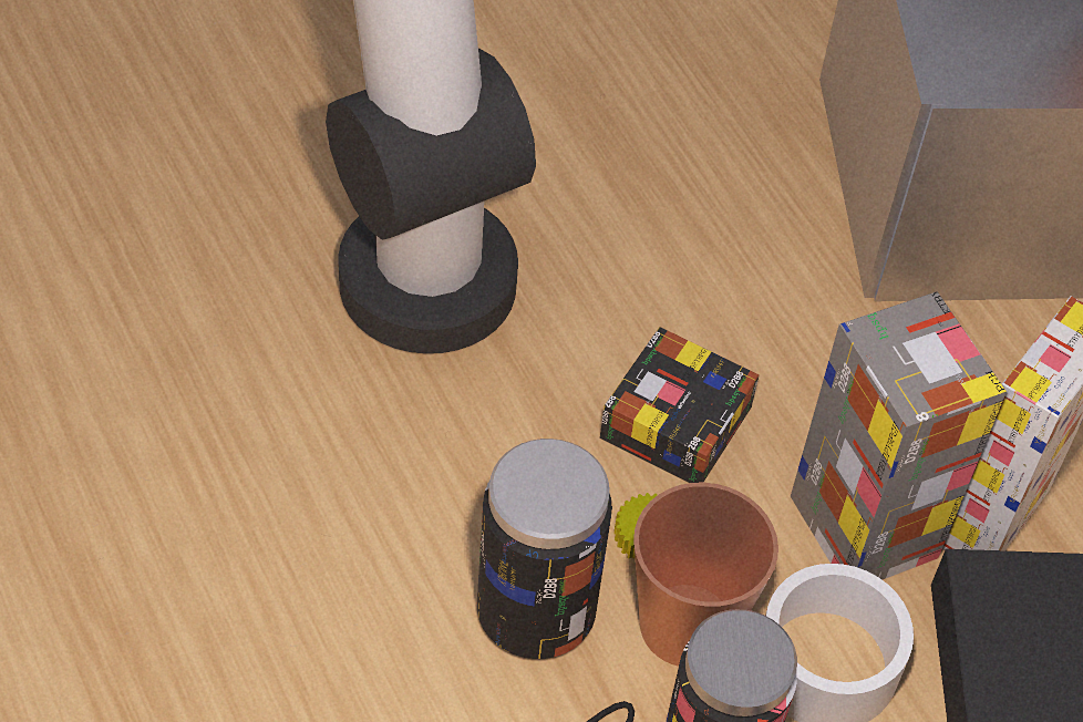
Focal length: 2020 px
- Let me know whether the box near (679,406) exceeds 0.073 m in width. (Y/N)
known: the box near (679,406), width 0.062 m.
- N.
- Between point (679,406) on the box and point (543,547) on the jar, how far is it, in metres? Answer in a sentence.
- A straight line from point (543,547) on the jar to point (679,406) on the box would be 0.163 m long.
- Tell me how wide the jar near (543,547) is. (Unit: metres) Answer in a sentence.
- Edge to edge, the jar near (543,547) spans 0.055 m.
